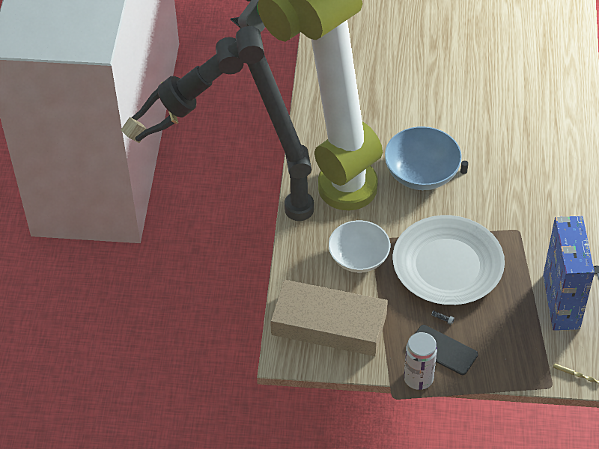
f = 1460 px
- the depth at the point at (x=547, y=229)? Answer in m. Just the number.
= 3.36
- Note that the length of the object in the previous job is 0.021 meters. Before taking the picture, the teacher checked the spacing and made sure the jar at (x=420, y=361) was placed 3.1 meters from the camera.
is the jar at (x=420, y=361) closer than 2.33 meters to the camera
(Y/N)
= N
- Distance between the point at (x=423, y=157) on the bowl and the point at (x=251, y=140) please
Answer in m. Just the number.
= 1.02
